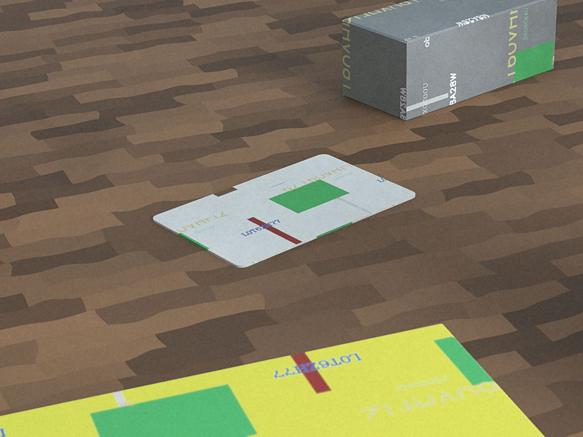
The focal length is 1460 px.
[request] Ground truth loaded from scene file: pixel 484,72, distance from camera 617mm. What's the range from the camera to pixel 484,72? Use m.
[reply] 0.617 m
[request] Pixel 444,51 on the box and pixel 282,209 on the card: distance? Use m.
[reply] 0.118 m
